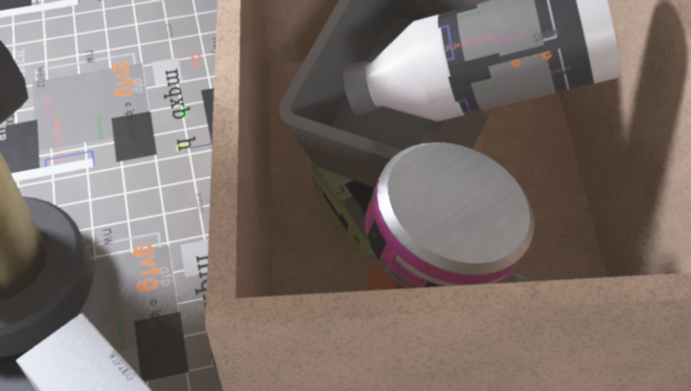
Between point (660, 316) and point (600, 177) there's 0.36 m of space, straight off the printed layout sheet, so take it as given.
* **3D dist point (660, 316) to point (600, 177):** 0.36 m.
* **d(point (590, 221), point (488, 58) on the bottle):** 0.31 m.
